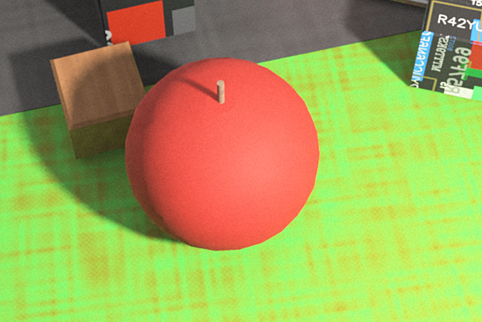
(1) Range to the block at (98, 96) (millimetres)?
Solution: about 401 mm
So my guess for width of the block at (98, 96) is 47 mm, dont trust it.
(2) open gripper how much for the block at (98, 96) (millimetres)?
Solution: about 33 mm
